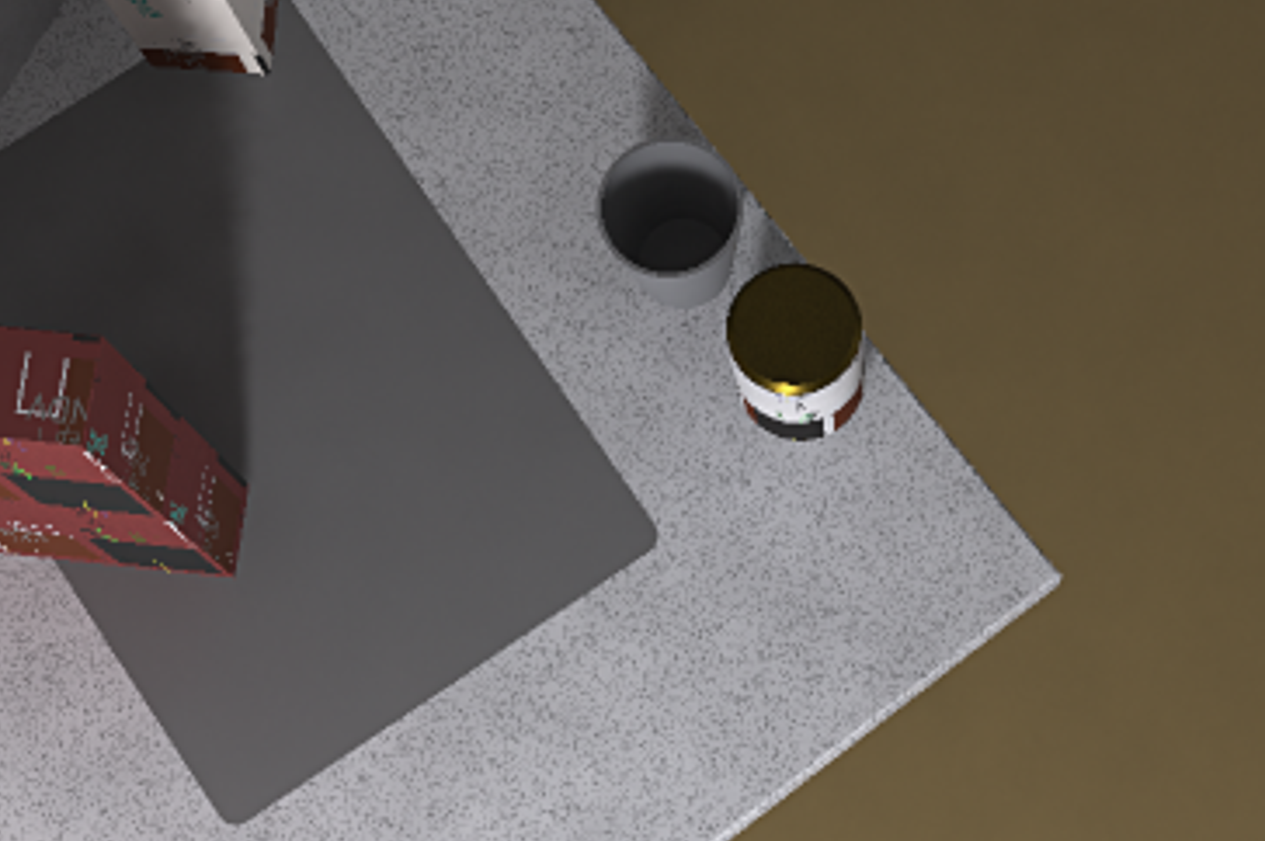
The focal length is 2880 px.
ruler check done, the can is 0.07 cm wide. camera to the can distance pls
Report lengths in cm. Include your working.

0.07 cm can't be right, so I'll go by the picture.
Physical size: about 7.1 cm
Edges: (731, 352), (863, 352)
Size in the image = 863 - 731 = 132 px
Distance from the camera = focal length * physical size / size in the image = 2880 * 7.1 / 132 = 154.9 cm
